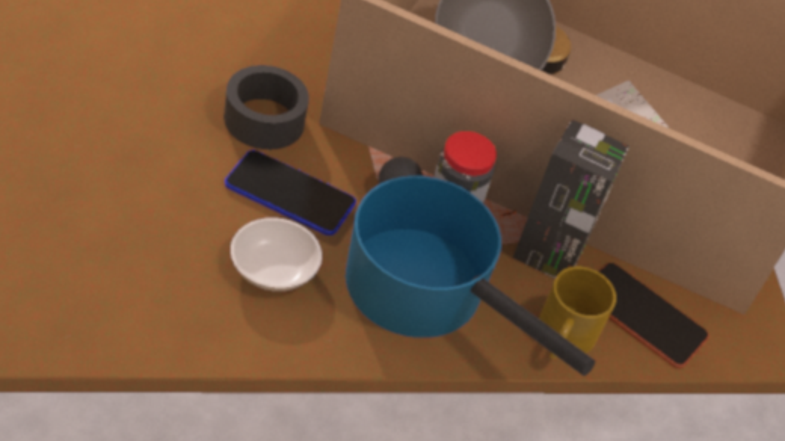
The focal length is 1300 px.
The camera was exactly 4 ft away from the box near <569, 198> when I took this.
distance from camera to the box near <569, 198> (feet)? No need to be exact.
4 ft
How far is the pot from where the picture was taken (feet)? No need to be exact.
4 ft
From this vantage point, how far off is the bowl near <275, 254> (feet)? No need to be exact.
4 ft
